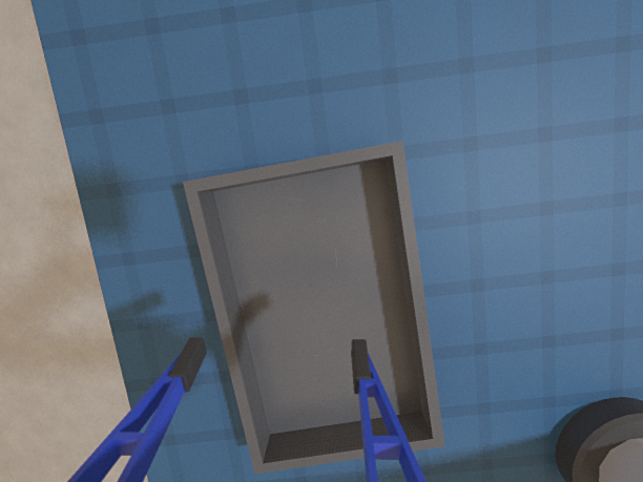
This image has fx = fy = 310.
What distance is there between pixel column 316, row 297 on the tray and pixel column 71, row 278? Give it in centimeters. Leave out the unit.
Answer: 101.5
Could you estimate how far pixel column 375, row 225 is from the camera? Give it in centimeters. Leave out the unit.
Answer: 21.1
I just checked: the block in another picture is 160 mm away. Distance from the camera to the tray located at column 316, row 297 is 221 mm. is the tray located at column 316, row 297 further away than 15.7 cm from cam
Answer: Yes.
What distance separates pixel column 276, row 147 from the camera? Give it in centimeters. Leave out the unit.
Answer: 20.7
